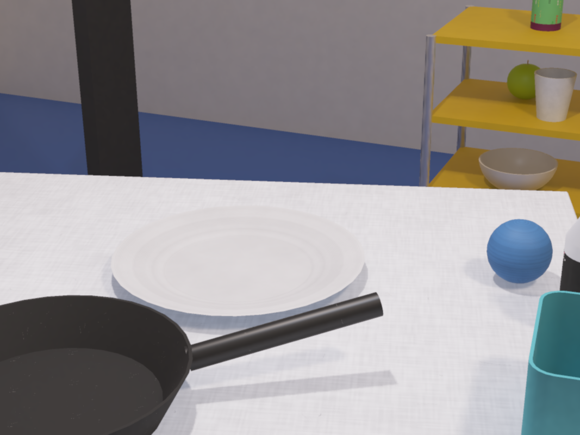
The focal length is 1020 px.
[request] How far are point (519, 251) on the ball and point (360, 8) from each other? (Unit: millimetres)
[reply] 3064 mm
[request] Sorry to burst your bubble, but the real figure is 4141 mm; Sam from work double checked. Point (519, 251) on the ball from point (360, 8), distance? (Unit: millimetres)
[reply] 4141 mm
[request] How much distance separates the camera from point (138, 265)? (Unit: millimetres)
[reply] 1458 mm
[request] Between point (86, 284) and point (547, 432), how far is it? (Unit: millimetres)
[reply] 695 mm
